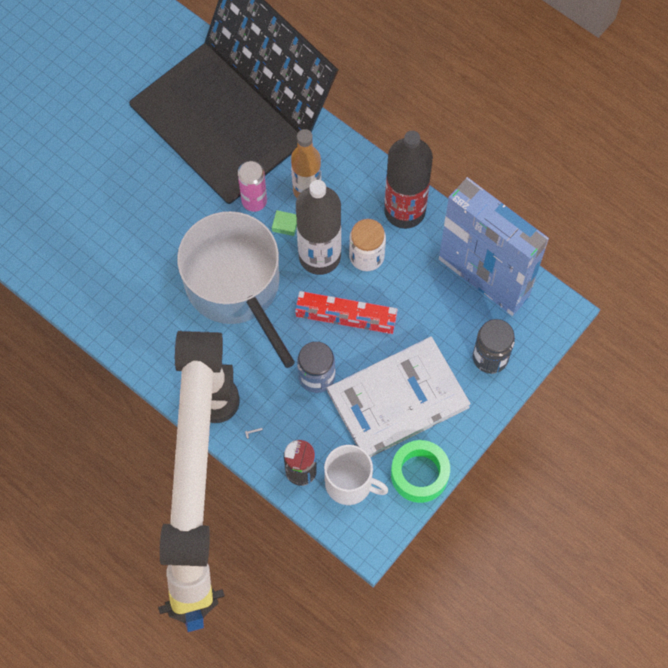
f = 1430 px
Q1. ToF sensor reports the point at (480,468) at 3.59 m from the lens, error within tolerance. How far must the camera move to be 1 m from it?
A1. It works out to 2.59 m.

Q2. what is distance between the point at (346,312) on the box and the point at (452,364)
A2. Going straight from the point at (346,312) on the box to the point at (452,364) covers 0.24 m.

